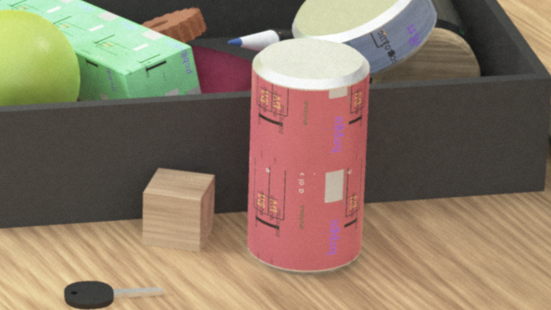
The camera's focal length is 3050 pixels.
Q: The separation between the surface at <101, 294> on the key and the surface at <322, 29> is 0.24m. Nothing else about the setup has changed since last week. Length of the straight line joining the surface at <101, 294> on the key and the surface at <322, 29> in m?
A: 0.24m
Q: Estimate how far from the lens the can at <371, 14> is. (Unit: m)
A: 1.8m
